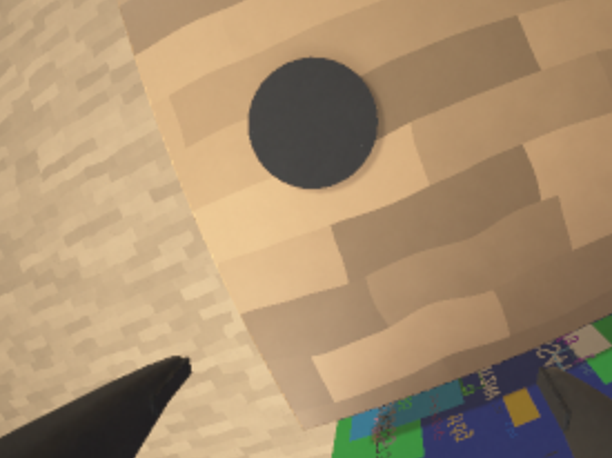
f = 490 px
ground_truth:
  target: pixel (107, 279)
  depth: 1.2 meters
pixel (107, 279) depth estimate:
1.2 meters
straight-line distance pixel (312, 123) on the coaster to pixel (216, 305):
0.88 meters
